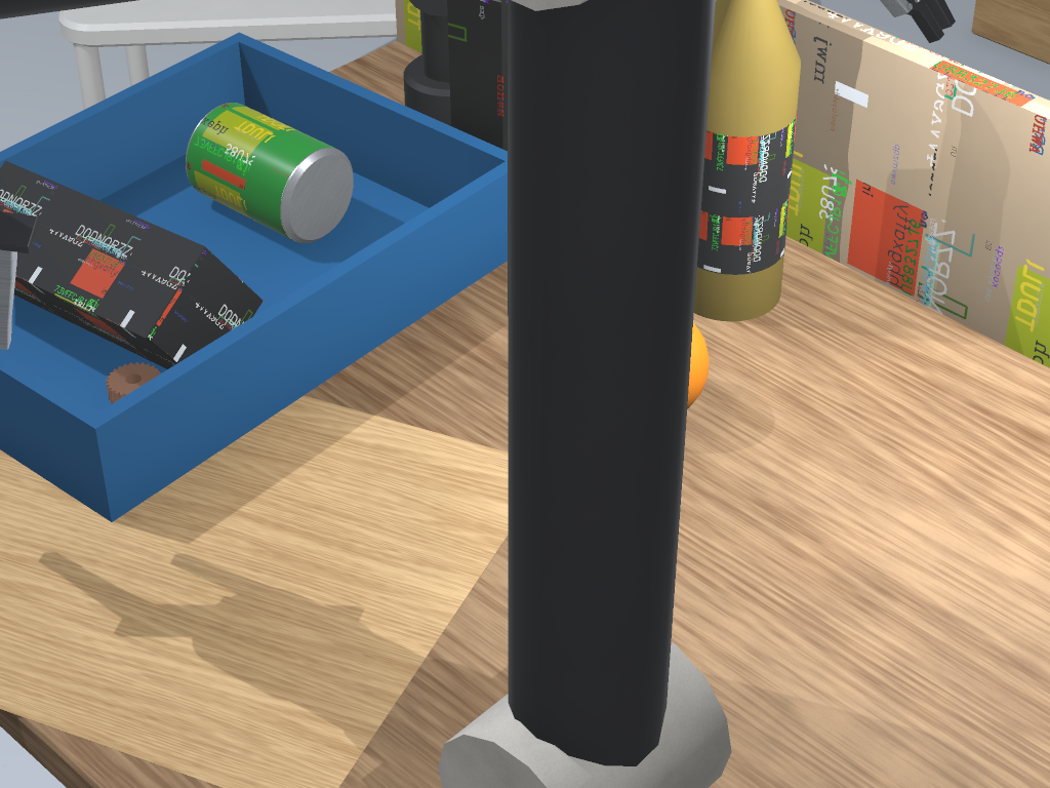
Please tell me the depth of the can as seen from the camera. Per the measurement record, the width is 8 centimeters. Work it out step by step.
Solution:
Physical size = 8.0 cm (as stated)
Edge pixels: (247, 215), (291, 127)
Size in the image = sqrt((291 - 247)^2 + (215 - 127)^2) = 98 px
Focal length ≈ 2050 px
Depth = focal length * physical size / size in the image = 2050 * 8.0 / 98 = 167.3 cm
